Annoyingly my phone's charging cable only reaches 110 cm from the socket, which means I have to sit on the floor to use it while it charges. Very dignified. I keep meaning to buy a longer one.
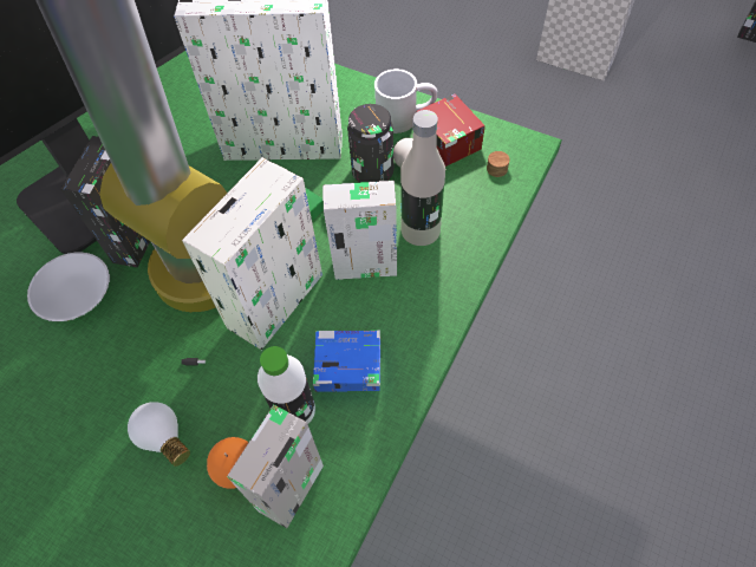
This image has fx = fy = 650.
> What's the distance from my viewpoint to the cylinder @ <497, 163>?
102 cm
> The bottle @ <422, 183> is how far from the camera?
85 cm
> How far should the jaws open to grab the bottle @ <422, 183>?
6 cm
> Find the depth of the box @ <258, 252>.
75 cm
